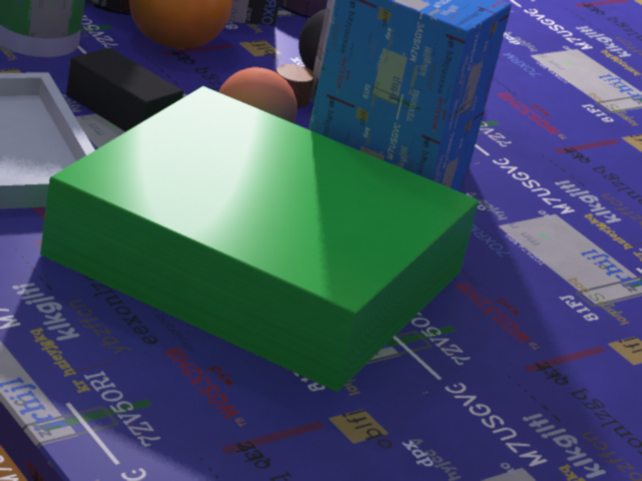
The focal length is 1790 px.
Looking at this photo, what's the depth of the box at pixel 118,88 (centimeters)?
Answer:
122.8
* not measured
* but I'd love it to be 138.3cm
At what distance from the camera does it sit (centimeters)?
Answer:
122.8
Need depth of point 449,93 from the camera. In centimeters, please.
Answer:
111.7
